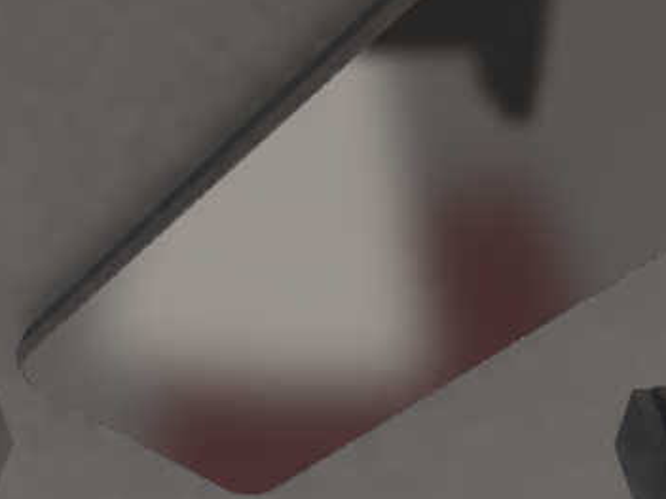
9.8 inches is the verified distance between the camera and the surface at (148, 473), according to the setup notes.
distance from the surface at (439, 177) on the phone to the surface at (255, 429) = 3.8 inches
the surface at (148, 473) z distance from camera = 9.8 inches
